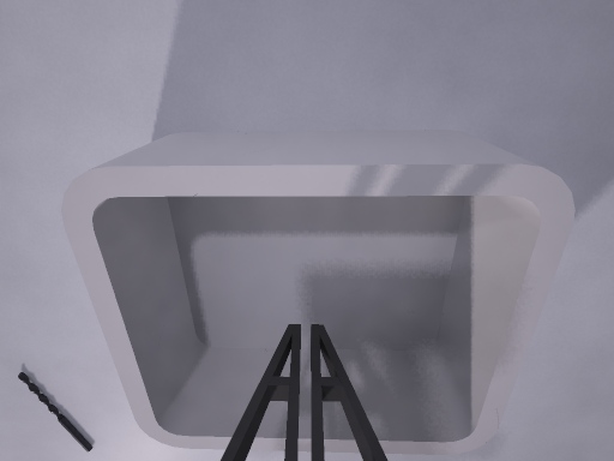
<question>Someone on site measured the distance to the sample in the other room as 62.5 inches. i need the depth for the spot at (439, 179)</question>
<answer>2.7 inches</answer>
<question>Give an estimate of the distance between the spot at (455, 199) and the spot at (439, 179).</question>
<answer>1.9 inches</answer>
